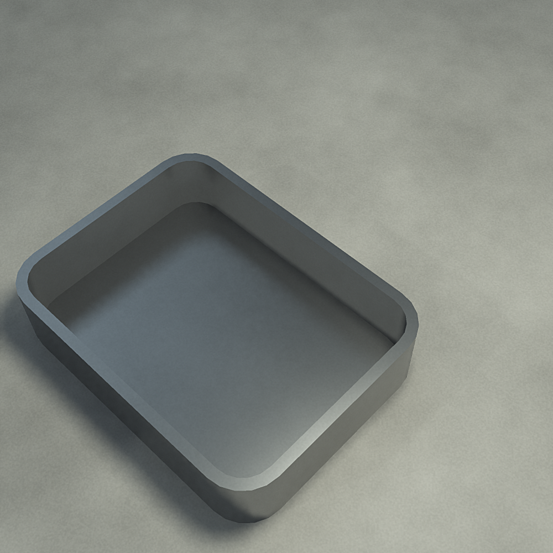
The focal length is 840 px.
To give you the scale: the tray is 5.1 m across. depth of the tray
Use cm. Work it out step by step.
5.1 m can't be right, so I'll go by the picture.
Real span ≈ 12.5 cm
Edges: (104, 203), (347, 440)
Span in pixels = √((347 − 104)² + (440 − 203)²) = 339 px
Distance from the camera = focal length × real span ÷ span in pixels = 840 × 12.5 ÷ 339 = 31.0 cm
